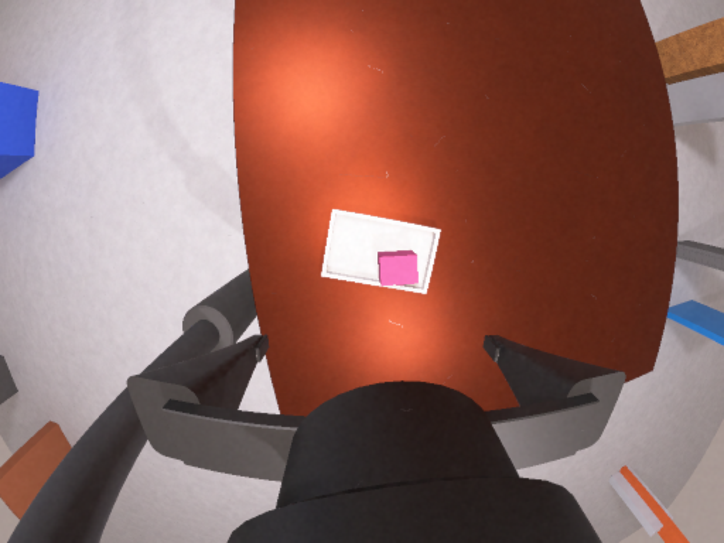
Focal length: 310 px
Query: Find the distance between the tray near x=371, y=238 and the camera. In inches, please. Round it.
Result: 16
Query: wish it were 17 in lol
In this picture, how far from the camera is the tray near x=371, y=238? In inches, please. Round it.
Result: 16
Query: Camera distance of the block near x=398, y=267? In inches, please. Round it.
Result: 15
